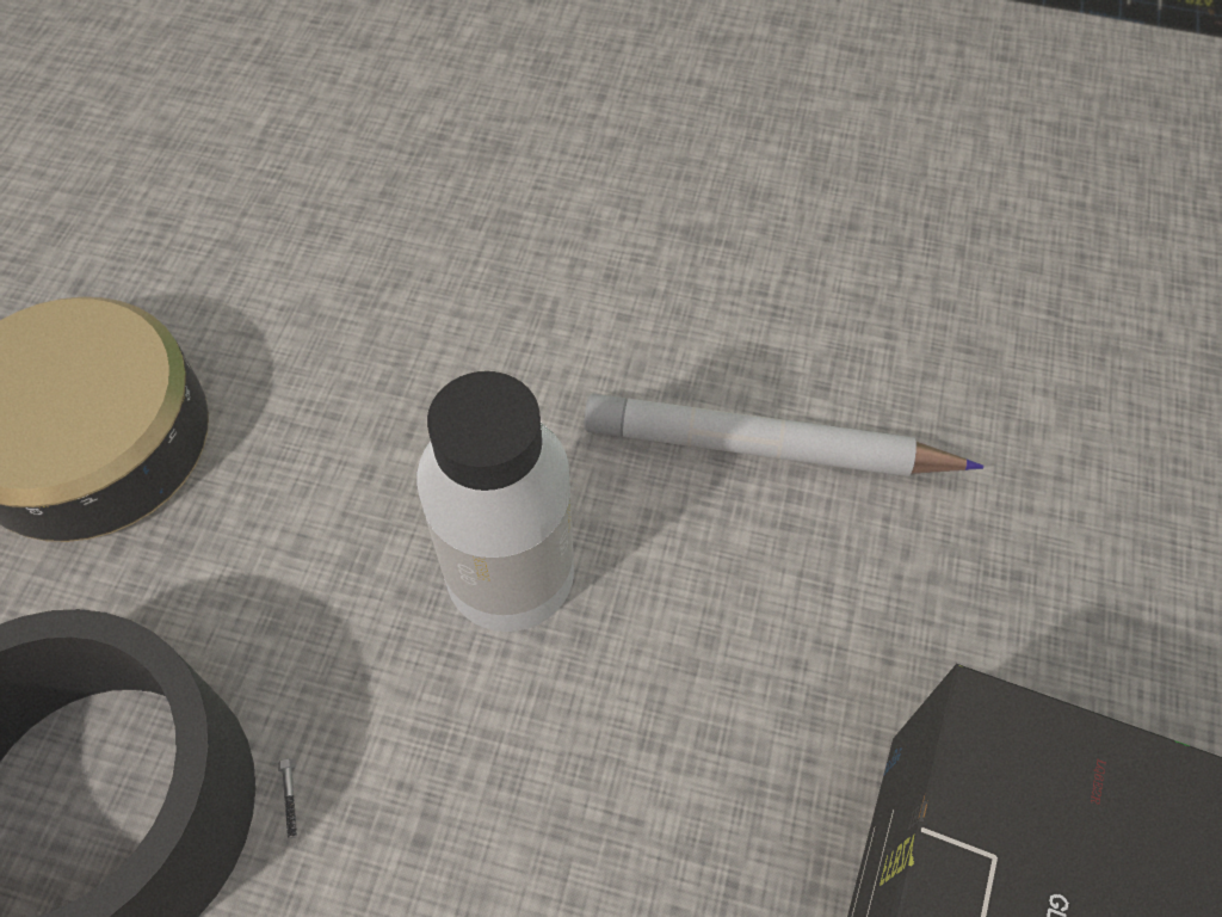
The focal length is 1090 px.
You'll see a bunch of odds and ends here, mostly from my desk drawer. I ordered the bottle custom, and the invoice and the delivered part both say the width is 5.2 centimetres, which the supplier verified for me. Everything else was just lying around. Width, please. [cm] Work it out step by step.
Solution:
Real span = 5.2 cm (as stated)
Answer: 5.2 cm
